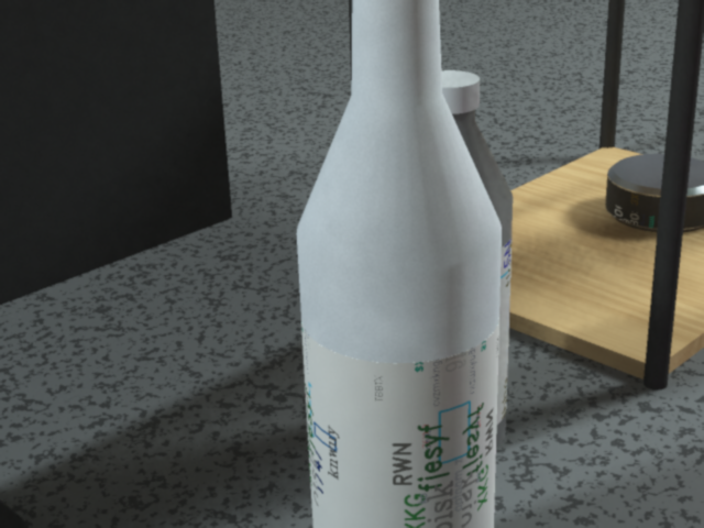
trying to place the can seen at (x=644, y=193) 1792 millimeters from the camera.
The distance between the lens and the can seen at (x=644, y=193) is 820 millimeters.
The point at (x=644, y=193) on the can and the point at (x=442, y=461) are 459 millimeters apart.
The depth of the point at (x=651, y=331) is 642 millimeters.
